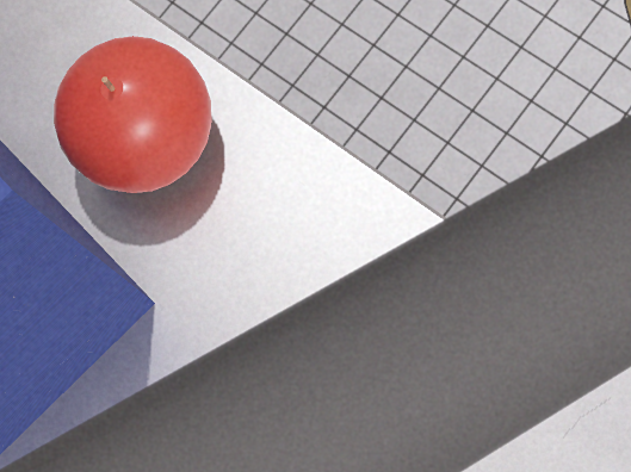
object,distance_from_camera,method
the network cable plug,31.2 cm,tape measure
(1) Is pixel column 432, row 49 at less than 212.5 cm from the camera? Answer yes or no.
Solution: Yes.
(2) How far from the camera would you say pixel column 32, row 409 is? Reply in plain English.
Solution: About 56.5 cm from the camera.
